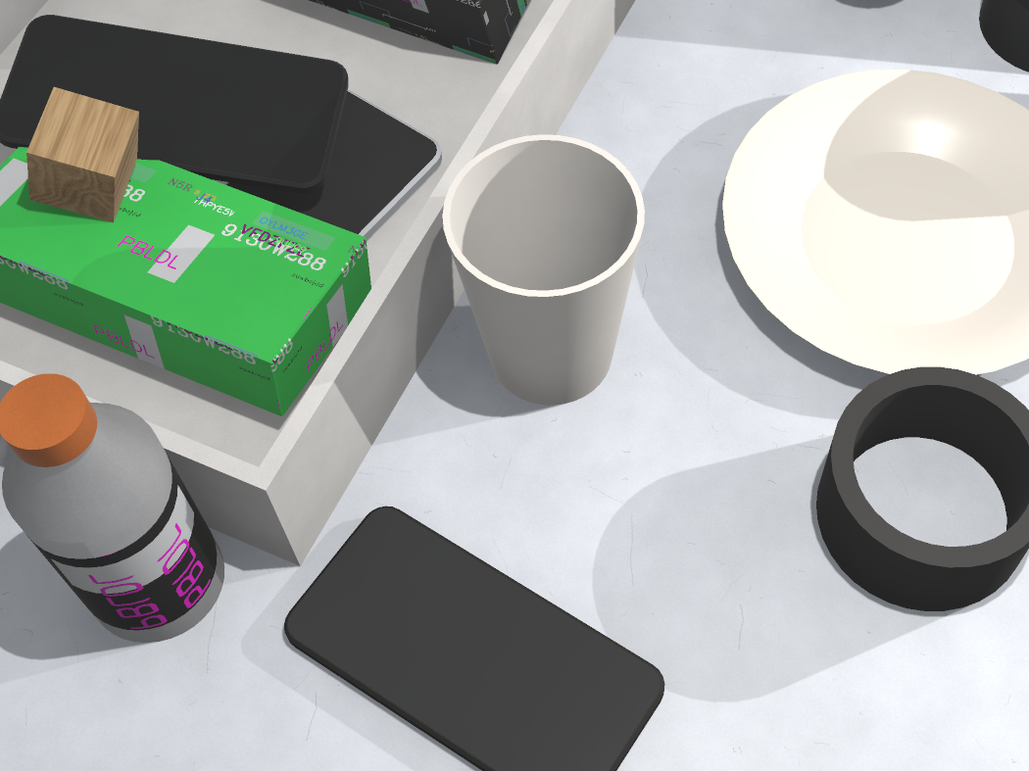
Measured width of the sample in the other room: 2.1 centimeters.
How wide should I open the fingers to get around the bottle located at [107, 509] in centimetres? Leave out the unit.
5.7
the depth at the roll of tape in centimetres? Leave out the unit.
64.3
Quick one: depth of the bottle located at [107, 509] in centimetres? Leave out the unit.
51.5
